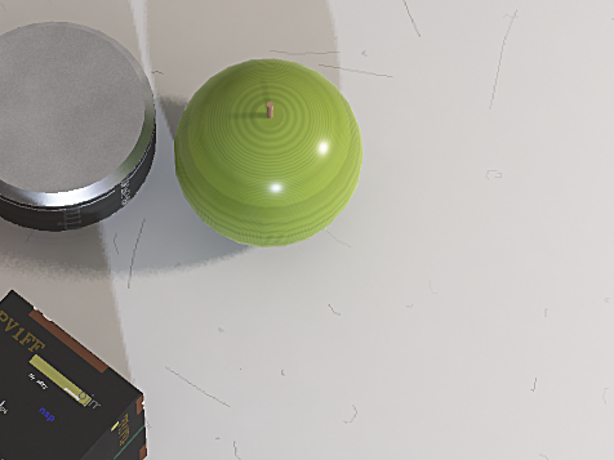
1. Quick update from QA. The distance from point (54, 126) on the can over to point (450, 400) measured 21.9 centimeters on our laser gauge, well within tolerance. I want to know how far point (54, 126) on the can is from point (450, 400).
21.9 centimeters
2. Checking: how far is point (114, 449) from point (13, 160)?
15.3 centimeters
